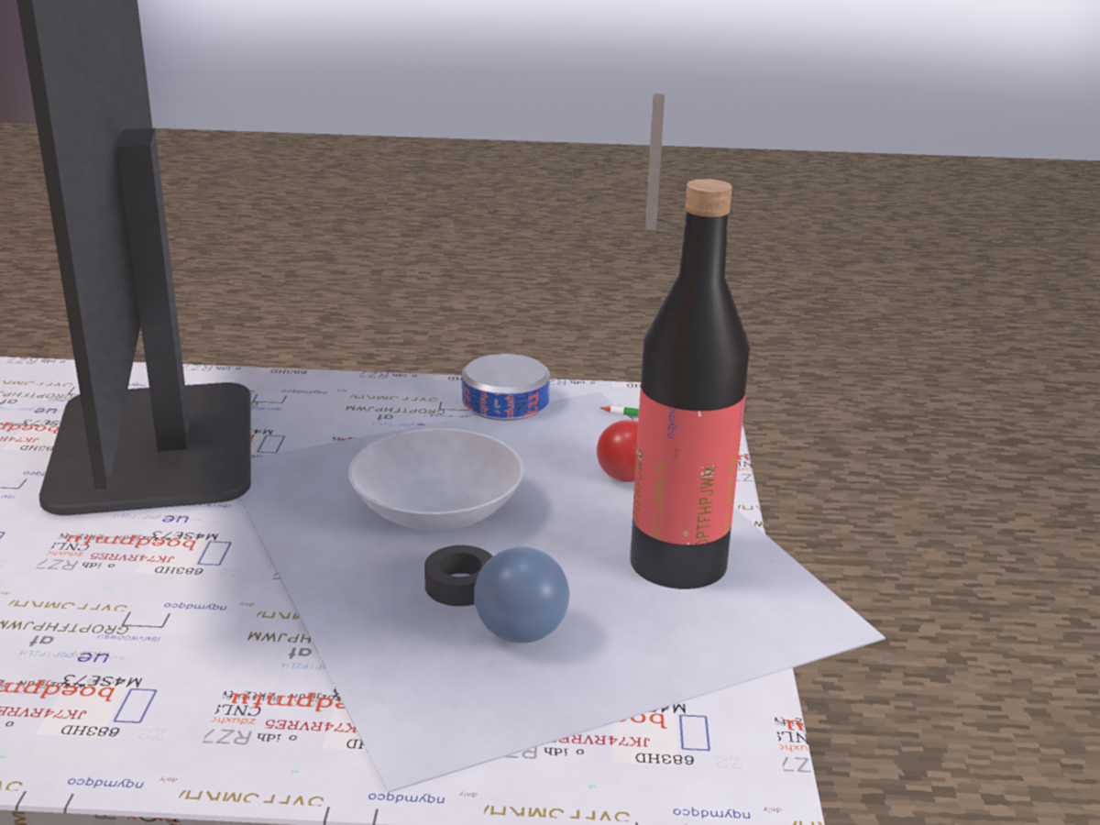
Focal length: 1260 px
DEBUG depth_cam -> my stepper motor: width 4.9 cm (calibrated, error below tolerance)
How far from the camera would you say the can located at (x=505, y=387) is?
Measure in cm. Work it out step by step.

True size ≈ 8.2 cm
Edges: (462, 387), (549, 387)
Apparent size = 549 − 462 = 87 px
Depth = focal length × true size / apparent size = 1260 × 8.2 / 87 = 118.8 cm
